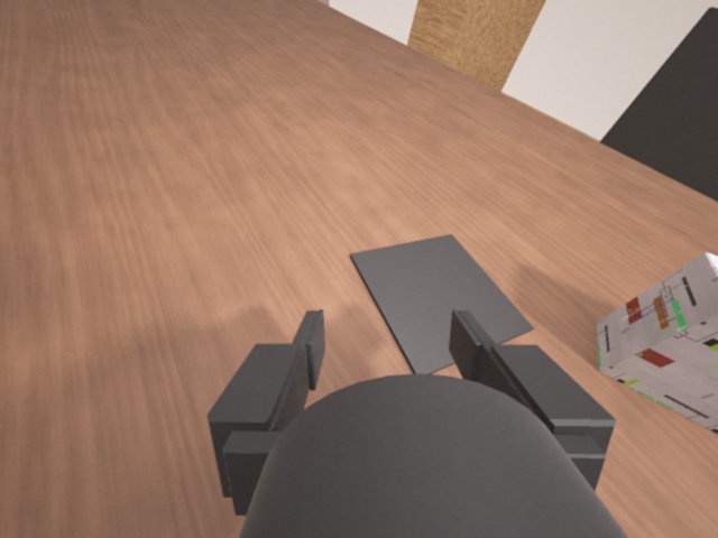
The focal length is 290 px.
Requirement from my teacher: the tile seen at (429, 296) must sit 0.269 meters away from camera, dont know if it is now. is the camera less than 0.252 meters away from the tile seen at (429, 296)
Yes.
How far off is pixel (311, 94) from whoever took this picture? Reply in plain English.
The camera sees pixel (311, 94) at a depth of 0.426 meters.
